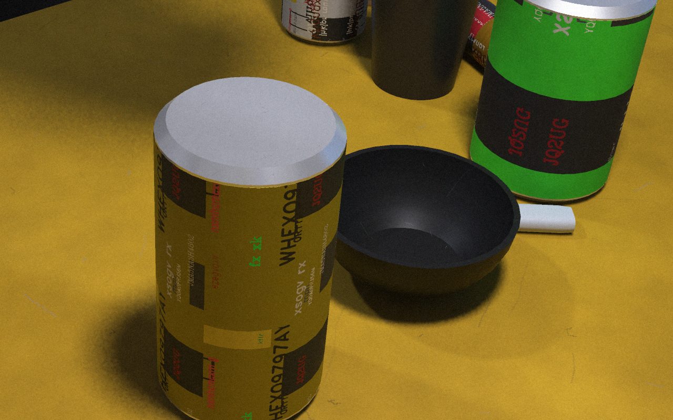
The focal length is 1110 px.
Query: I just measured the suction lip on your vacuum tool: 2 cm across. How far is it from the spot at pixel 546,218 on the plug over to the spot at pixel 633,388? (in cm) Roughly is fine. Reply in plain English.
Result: The distance from the spot at pixel 546,218 on the plug to the spot at pixel 633,388 is 11 cm.
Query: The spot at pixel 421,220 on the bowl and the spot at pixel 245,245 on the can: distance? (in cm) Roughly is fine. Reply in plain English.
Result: Between the spot at pixel 421,220 on the bowl and the spot at pixel 245,245 on the can, the distance is 18 cm.
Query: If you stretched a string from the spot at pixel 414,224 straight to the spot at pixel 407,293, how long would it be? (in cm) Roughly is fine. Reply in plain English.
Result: In the real scene, the spot at pixel 414,224 and the spot at pixel 407,293 are separated by 7 cm, point to point.
